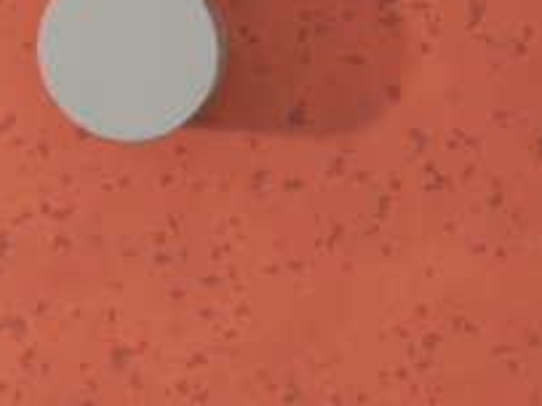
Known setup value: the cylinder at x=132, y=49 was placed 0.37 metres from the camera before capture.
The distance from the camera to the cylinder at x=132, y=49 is 0.37 metres.
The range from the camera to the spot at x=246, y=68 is 0.417 metres.
